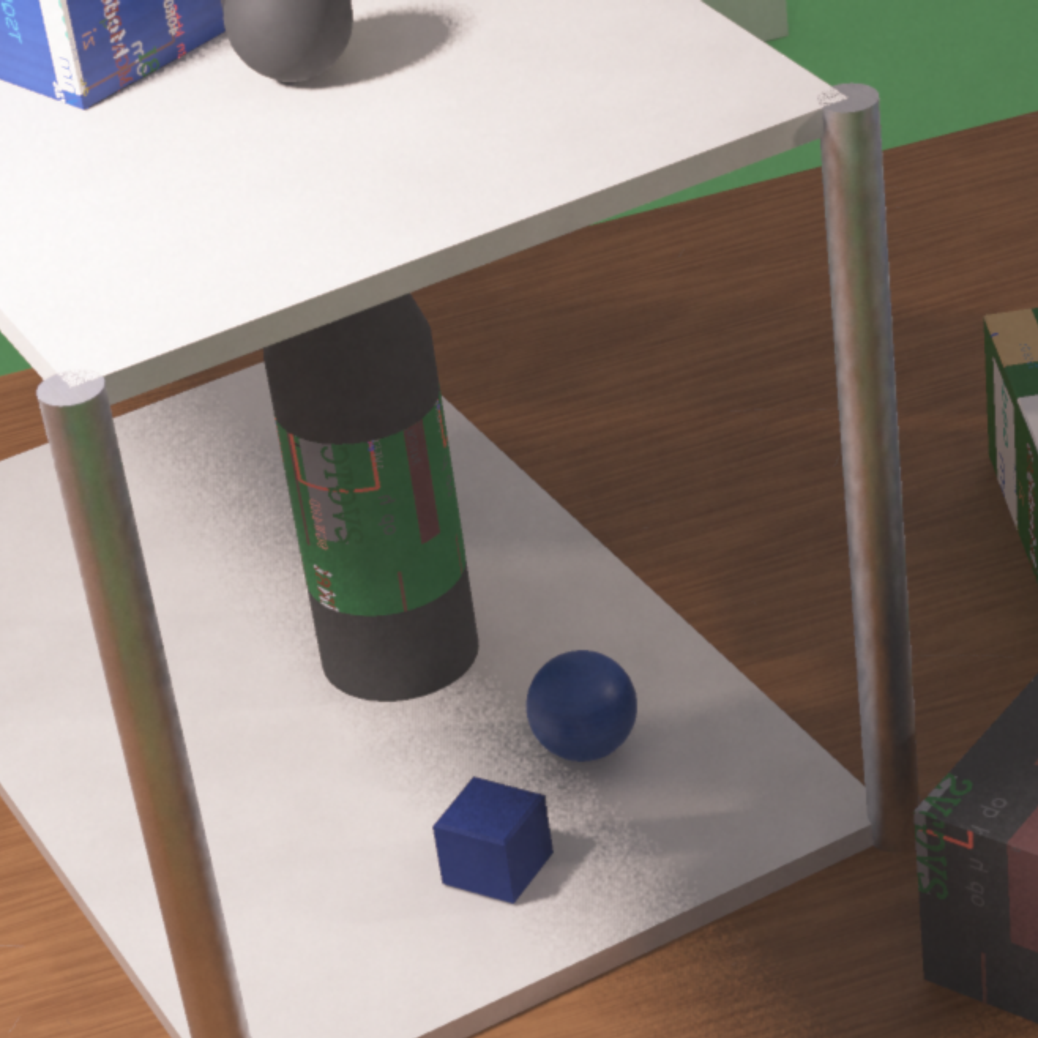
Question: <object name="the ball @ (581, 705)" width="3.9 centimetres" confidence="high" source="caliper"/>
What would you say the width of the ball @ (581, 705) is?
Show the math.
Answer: Physical span ≈ 3.9 cm (your figure)
There's nothing to calculate: the width is 3.9 cm.
